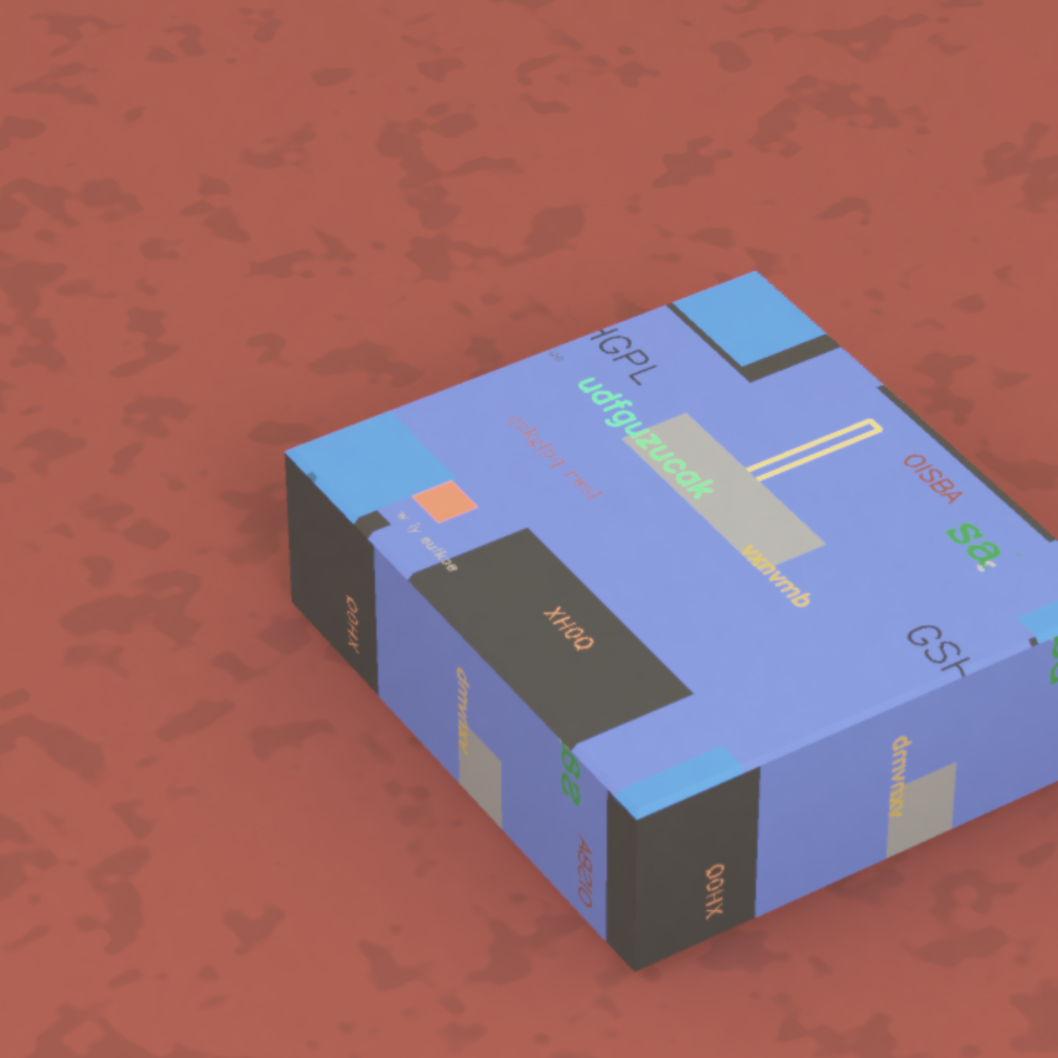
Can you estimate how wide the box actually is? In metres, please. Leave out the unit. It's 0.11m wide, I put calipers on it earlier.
0.11
